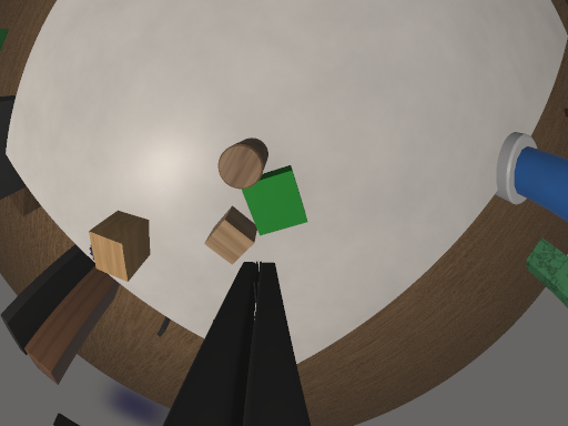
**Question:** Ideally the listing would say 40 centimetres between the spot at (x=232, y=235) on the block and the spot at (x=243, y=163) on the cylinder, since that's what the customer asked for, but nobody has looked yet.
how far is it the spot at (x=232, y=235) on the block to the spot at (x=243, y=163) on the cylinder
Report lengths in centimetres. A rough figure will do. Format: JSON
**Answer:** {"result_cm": 7}

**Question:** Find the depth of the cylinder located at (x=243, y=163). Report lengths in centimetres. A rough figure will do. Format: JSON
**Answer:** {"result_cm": 12}

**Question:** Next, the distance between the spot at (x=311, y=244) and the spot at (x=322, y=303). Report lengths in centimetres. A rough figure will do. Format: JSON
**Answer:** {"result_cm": 8}

